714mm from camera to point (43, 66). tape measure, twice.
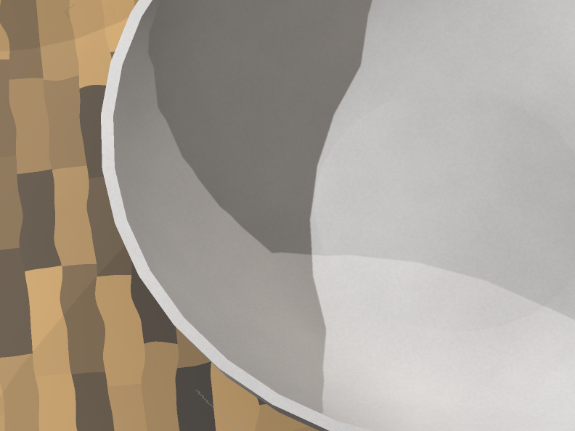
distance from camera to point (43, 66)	714mm
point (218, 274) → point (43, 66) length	86mm
